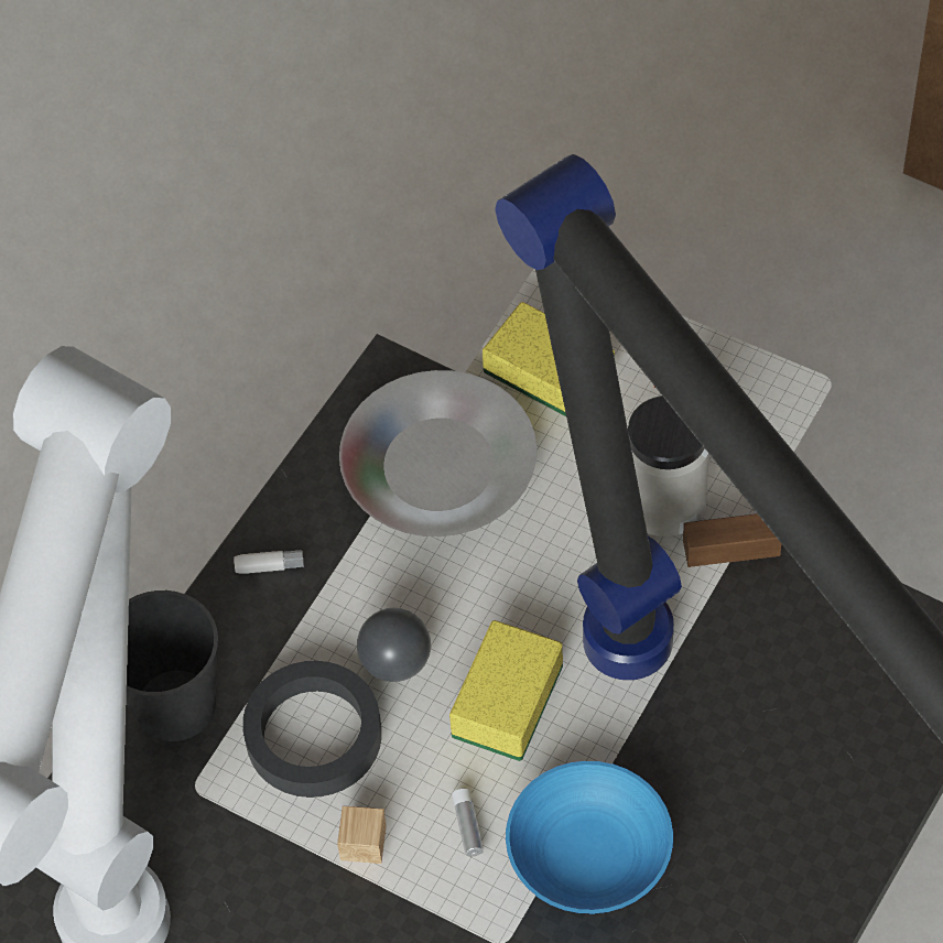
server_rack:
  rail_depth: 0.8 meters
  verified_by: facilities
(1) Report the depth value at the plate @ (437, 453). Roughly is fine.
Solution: 2.2 meters.
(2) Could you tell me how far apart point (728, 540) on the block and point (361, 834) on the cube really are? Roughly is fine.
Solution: 0.4 meters.
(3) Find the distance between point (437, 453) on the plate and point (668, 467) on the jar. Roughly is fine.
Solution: 0.2 meters.
